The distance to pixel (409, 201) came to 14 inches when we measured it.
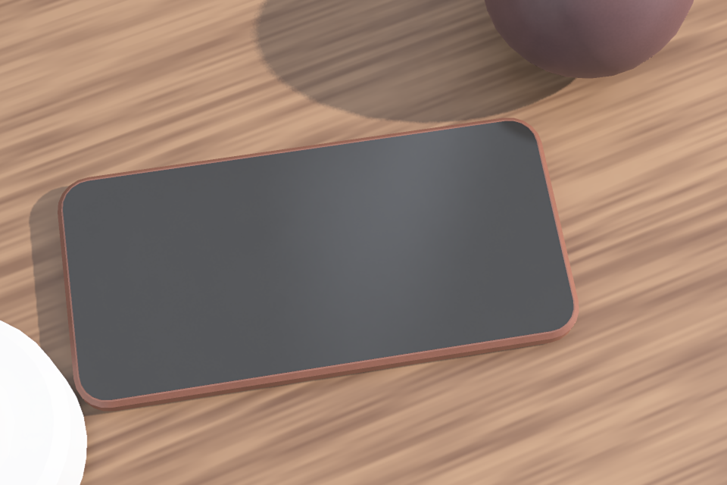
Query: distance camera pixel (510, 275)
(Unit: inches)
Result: 13.8 inches.
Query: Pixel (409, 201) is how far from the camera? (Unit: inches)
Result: 14 inches.
